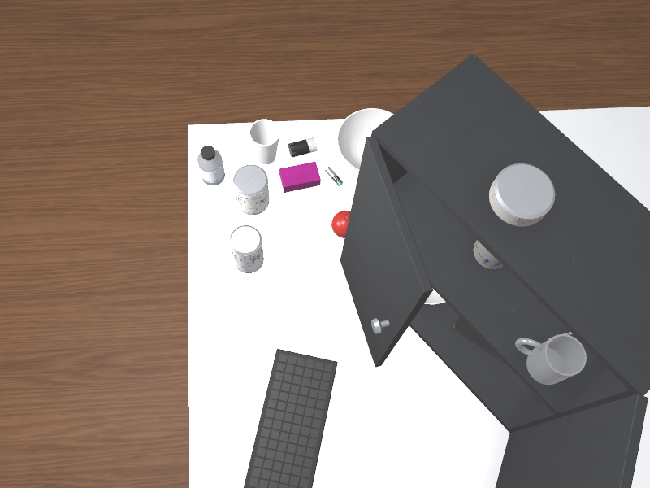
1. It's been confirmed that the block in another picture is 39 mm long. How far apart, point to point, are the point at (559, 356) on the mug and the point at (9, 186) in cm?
205.7
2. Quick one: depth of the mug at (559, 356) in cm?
113.1
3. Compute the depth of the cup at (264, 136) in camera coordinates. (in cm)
152.1
